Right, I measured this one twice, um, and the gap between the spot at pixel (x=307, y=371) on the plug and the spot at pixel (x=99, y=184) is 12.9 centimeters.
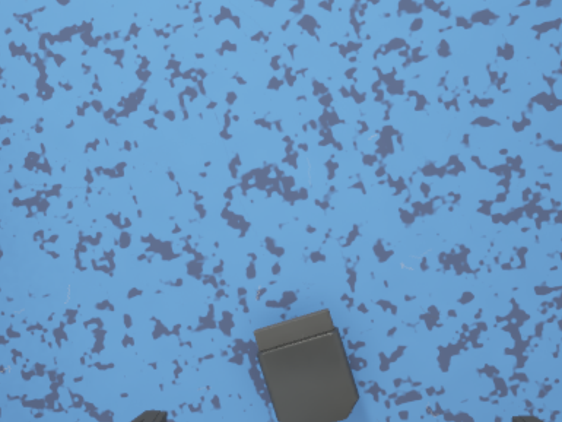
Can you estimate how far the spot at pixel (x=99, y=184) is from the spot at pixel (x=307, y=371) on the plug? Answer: 12.9 centimeters.
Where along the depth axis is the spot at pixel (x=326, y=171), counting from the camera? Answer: About 21 centimeters.
